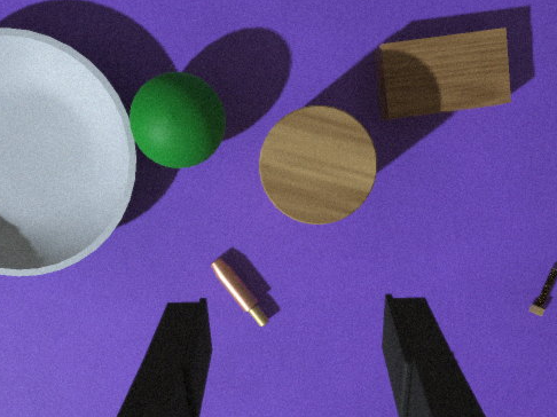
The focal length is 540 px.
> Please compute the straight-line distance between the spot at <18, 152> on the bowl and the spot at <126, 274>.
7.3 cm
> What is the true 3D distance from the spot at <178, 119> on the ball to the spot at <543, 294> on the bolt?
18.7 cm
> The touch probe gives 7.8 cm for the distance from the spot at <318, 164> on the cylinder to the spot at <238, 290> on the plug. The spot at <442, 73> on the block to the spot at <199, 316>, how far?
18.4 cm
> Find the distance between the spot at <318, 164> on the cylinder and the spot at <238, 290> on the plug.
7.8 cm
